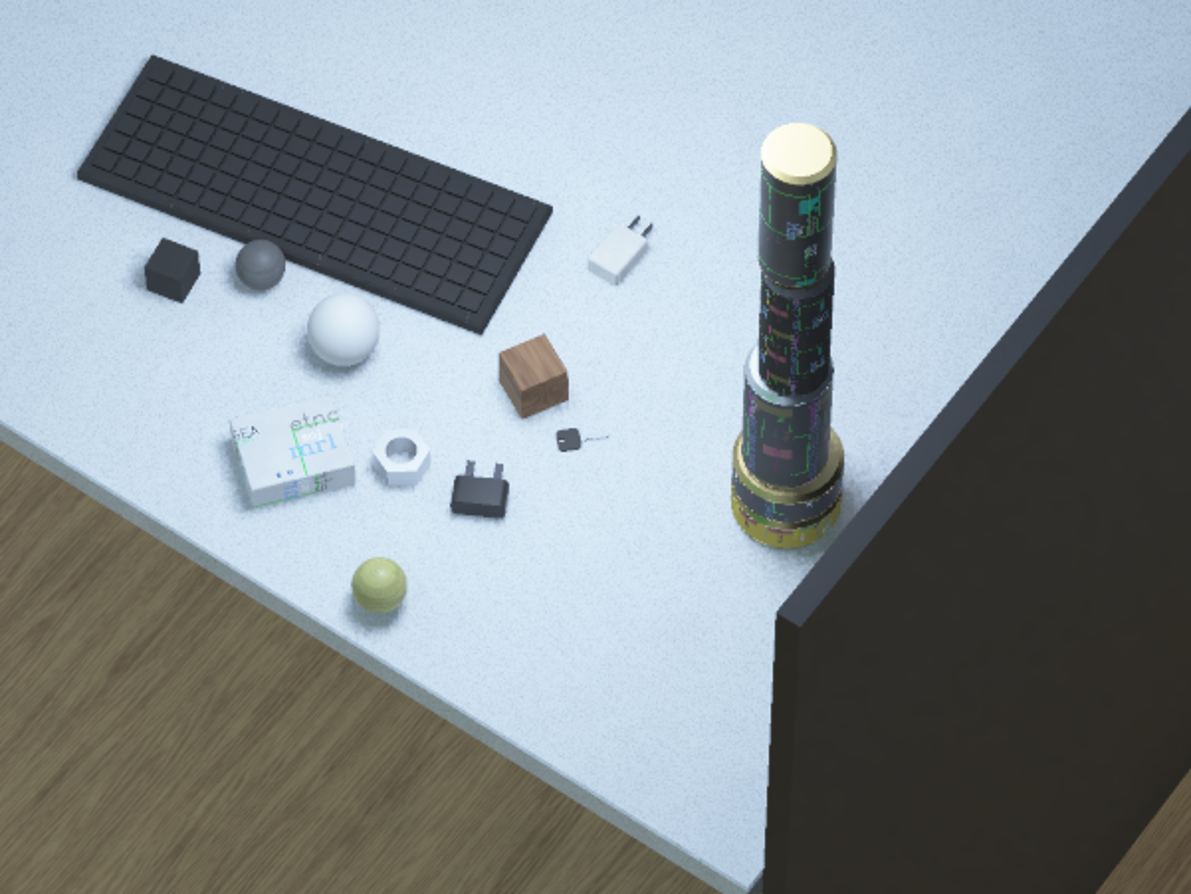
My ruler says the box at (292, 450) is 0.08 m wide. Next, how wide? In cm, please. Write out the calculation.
Real size ≈ 8.0 cm (from the question)
So the width is 8.0 cm.
